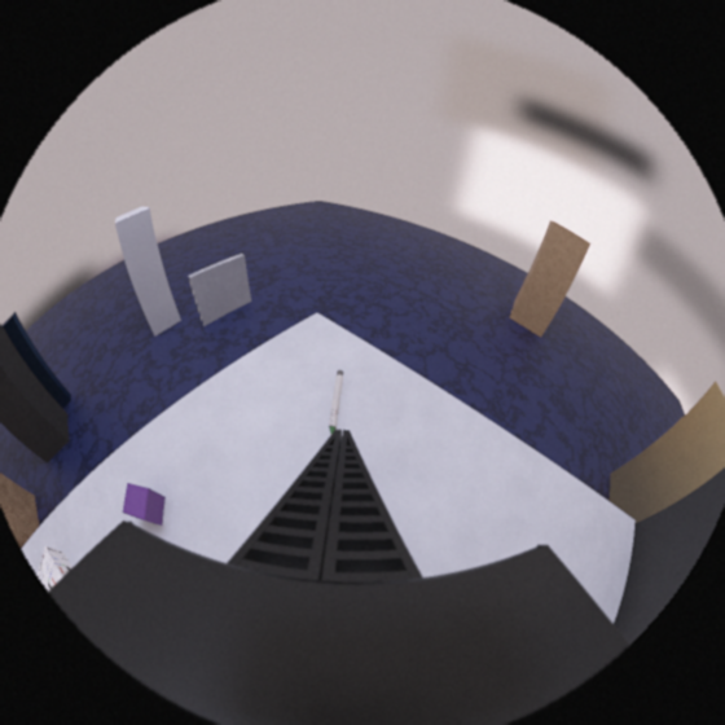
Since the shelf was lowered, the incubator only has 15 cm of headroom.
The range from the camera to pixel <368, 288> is 182 cm.
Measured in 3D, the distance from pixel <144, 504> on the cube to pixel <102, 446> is 124 cm.
